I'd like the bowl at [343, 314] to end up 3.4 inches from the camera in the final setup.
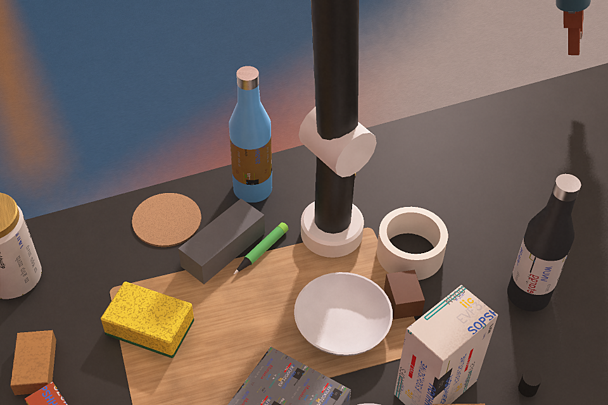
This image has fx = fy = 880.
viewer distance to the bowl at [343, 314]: 47.1 inches
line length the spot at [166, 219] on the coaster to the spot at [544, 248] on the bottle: 21.5 inches
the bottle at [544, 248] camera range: 43.6 inches
